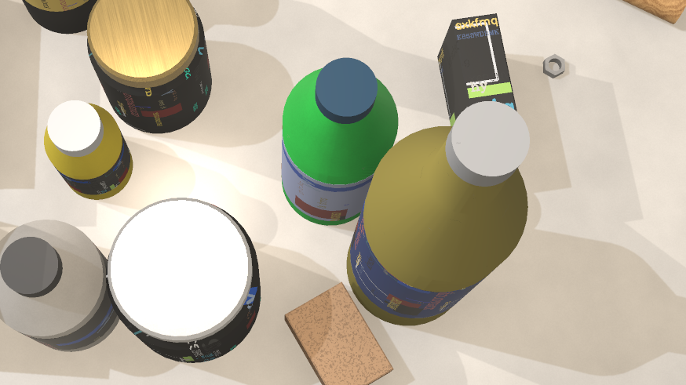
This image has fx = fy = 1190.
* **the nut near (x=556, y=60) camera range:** 78.3 cm
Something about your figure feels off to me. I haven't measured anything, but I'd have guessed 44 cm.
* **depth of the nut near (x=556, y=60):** 78.3 cm
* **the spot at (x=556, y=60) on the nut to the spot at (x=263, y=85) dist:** 19.2 cm
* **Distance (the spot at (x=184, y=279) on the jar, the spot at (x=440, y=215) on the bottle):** 17 cm
